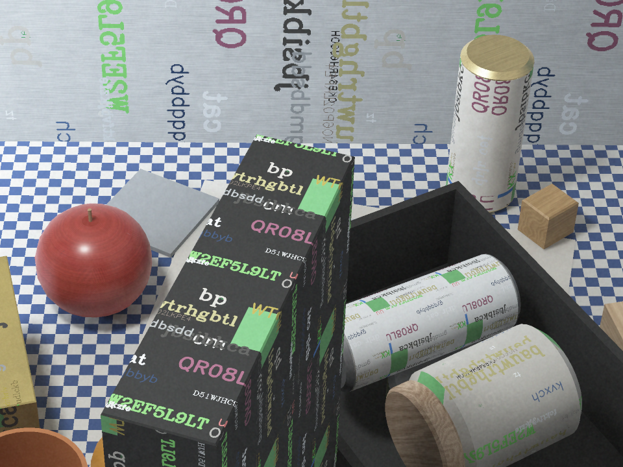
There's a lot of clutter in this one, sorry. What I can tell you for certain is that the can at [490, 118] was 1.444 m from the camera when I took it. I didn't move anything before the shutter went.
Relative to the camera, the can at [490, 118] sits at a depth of 1.444 m.
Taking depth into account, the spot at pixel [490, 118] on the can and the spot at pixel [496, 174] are 0.066 m apart.
